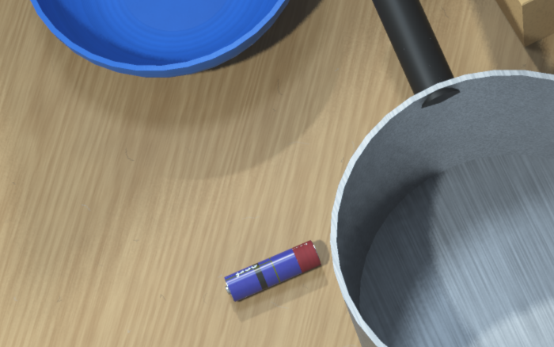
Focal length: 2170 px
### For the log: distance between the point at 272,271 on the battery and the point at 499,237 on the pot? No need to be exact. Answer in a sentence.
My estimate is 0.12 m.

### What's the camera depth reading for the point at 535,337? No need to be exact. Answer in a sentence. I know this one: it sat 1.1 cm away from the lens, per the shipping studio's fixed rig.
Roughly 1.11 m. The 1.1 cm figure must have the wrong number or unit.

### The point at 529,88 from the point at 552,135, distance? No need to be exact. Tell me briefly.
Around 0.05 m, point to point.

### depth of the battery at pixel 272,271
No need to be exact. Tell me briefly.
Somewhere near 1.13 m.

